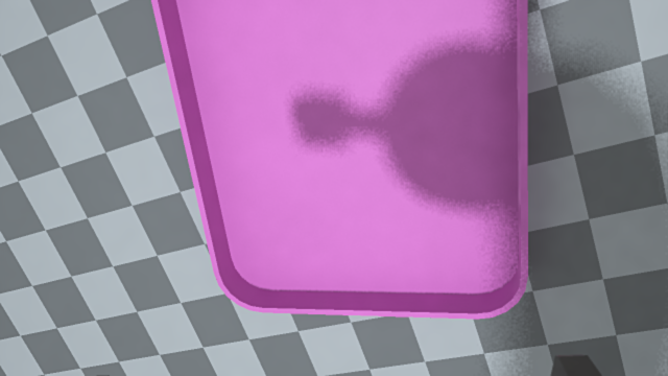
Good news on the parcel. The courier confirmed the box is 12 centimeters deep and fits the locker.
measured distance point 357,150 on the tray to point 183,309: 14 centimeters
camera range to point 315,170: 27 centimeters
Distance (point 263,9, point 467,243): 14 centimeters
